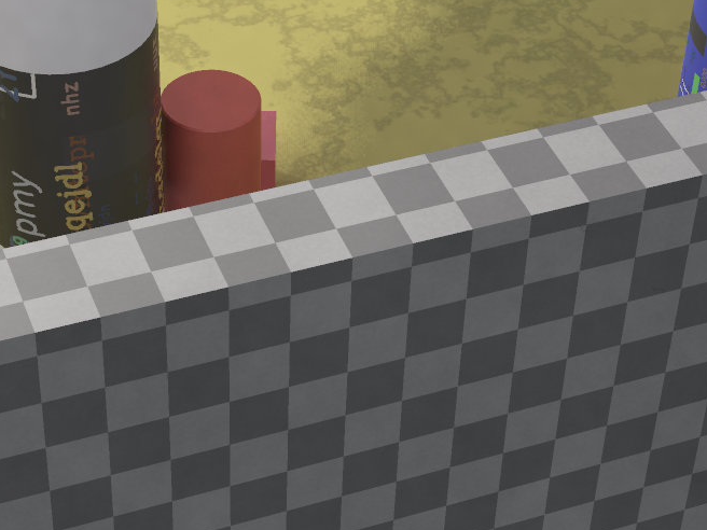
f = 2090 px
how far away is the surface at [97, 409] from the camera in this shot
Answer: 0.331 m
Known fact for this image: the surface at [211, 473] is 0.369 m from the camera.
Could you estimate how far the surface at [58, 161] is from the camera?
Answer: 0.662 m
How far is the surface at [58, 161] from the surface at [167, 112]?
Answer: 0.053 m
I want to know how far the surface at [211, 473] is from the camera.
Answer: 0.369 m
